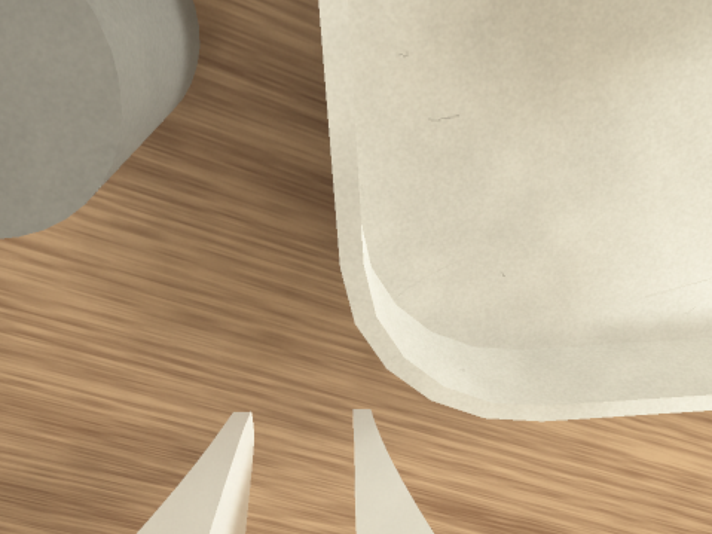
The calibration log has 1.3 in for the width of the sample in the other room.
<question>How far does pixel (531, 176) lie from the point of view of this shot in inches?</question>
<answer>5 in</answer>
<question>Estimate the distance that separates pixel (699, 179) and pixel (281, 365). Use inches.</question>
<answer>4 in</answer>
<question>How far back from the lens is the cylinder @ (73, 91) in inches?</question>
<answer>3 in</answer>
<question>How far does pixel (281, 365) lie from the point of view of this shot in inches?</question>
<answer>6 in</answer>
